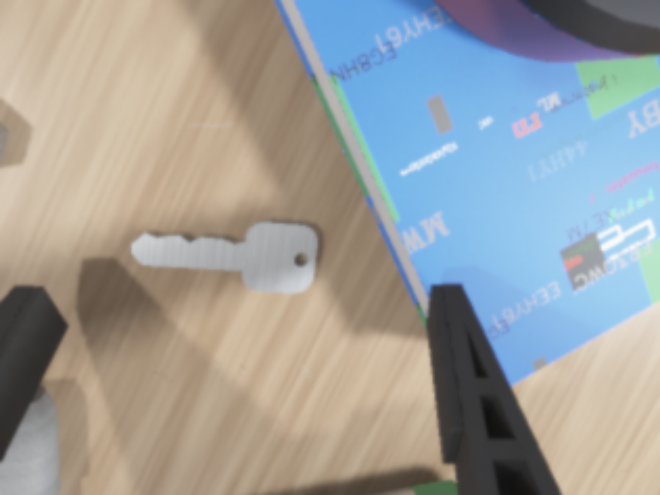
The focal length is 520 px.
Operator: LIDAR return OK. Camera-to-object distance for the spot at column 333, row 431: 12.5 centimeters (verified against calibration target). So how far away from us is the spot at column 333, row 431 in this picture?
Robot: 12.5 centimeters.
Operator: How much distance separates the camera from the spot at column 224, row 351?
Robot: 11.4 centimeters.
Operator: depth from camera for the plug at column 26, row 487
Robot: 10.5 centimeters.
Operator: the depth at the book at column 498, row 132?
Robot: 8.7 centimeters.
